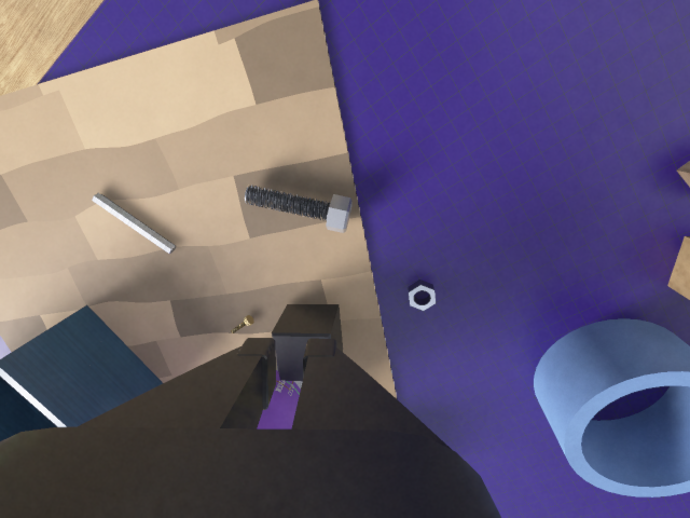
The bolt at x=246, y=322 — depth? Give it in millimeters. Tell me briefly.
Roughly 244 millimeters.
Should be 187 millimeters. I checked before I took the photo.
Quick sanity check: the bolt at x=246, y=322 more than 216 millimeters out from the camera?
no
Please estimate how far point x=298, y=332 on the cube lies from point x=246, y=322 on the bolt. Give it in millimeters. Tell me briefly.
42 millimeters
